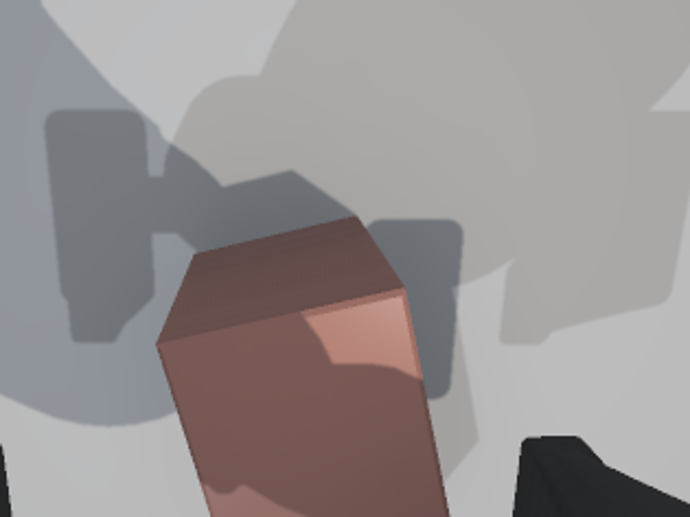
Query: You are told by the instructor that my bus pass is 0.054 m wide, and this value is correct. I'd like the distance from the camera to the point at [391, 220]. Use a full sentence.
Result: The point at [391, 220] is at a depth of 0.131 m.
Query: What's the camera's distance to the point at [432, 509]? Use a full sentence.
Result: The depth of the point at [432, 509] is 0.095 m.
